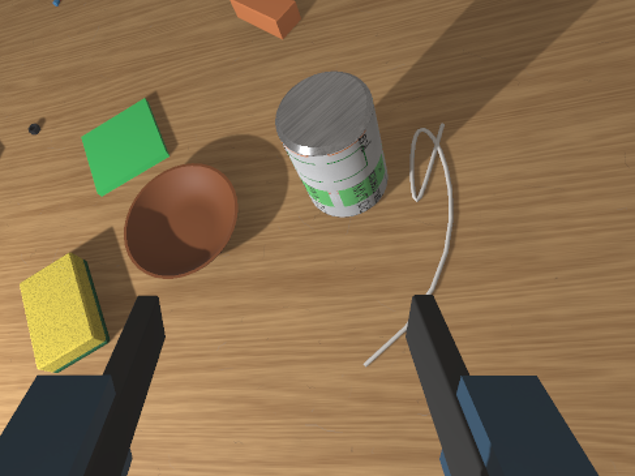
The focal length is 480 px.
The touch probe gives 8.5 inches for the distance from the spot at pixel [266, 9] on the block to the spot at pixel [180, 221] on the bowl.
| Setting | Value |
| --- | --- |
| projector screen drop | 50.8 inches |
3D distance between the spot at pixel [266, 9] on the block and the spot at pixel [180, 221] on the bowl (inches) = 8.5
